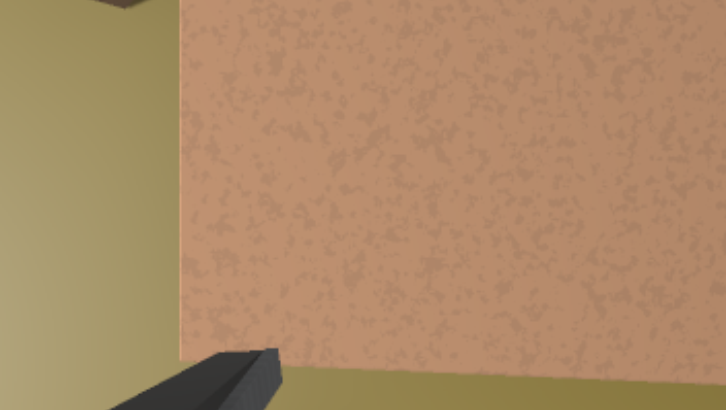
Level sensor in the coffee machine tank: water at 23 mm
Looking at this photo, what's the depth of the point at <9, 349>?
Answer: 300 mm.
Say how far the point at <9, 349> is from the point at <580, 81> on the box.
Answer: 197 mm.
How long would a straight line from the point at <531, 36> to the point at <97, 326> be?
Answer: 167 mm.
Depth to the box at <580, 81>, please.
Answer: 212 mm.
